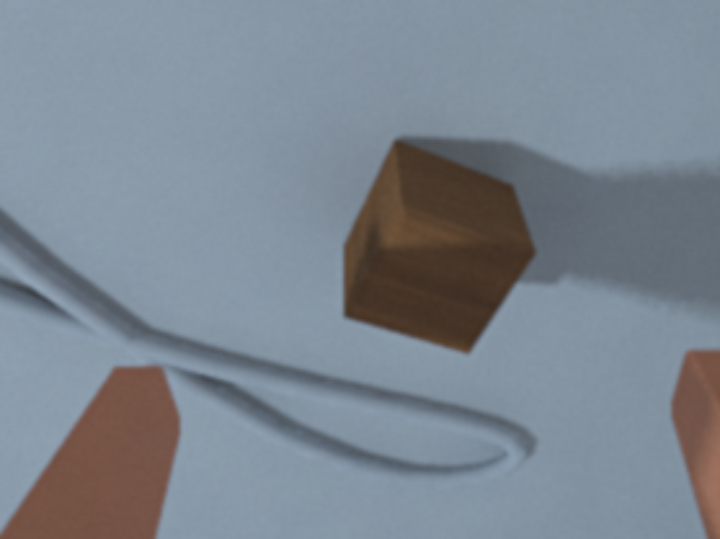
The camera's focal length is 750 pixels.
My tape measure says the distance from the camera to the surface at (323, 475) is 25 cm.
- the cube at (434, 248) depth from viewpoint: 16 cm
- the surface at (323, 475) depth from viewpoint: 25 cm
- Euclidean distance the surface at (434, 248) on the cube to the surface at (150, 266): 8 cm
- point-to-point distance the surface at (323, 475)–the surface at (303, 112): 13 cm
